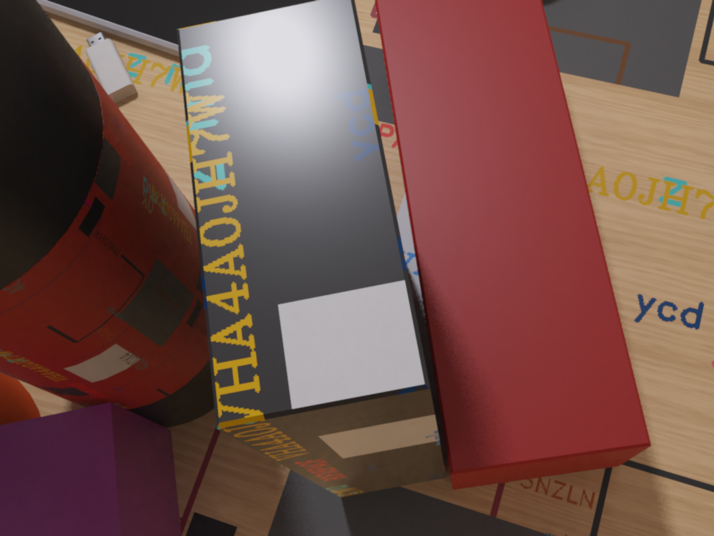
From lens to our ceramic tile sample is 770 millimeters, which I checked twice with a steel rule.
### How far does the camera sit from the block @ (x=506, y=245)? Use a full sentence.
The camera sees the block @ (x=506, y=245) at a depth of 264 millimeters.

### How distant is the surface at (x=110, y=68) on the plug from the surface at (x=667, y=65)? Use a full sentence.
Between the surface at (x=110, y=68) on the plug and the surface at (x=667, y=65), the distance is 238 millimeters.

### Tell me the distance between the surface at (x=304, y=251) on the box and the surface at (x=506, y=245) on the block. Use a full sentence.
The straight-line distance between the surface at (x=304, y=251) on the box and the surface at (x=506, y=245) on the block is 123 millimeters.

